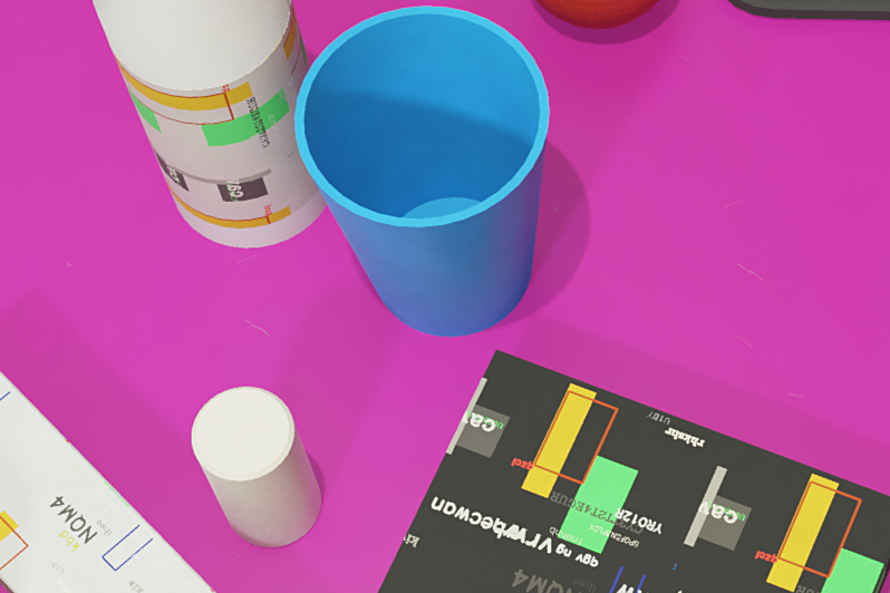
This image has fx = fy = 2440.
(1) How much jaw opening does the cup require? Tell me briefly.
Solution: 7.8 centimetres wide.
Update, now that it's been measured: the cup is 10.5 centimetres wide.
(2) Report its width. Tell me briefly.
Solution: 10.5 centimetres
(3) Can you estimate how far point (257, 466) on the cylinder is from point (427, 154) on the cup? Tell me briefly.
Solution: 19.7 centimetres
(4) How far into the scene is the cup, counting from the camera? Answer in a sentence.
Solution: The camera is 117.6 centimetres from the cup.
